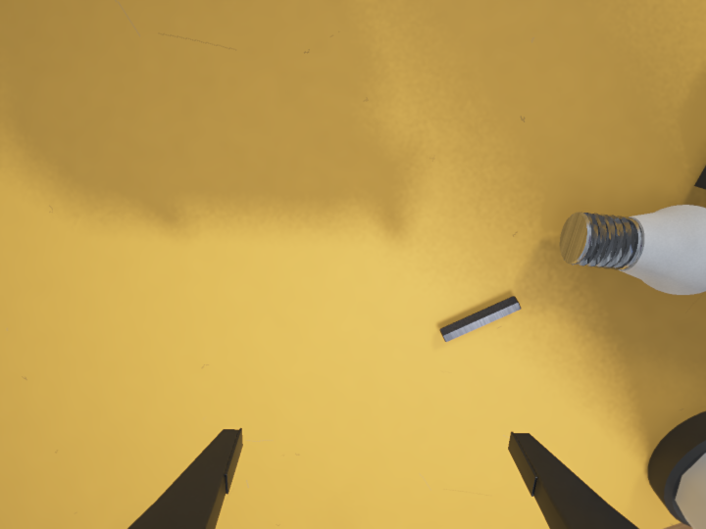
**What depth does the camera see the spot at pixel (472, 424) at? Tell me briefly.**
280 mm.

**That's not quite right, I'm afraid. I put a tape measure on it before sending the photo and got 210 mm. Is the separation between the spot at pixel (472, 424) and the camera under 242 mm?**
Yes.

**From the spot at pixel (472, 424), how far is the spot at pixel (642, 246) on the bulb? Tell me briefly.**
I get 110 mm.

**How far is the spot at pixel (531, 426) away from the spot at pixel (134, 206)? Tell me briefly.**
Straight line: 200 mm.

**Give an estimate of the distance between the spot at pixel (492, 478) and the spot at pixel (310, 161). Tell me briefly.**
I get 180 mm.

